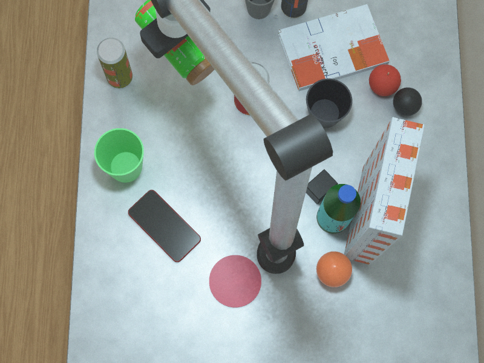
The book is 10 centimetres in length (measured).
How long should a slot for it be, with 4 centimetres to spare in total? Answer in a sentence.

That comes to 14 centimetres.

